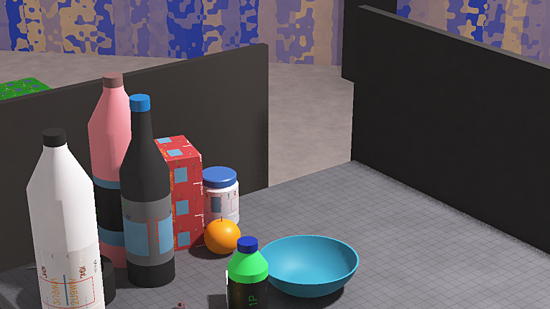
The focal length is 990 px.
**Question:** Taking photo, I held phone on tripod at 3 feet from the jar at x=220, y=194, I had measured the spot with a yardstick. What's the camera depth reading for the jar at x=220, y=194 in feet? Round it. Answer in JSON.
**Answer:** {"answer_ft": 3}

